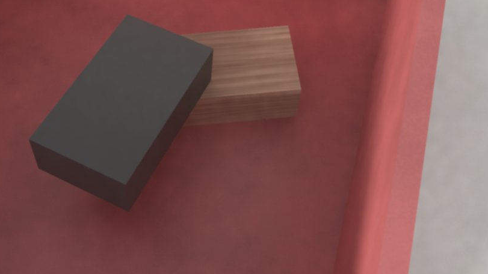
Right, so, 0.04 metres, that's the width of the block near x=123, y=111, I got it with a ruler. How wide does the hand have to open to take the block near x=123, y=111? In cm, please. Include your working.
Actual size: about 4.0 cm, as given
Answer: 4.0 cm
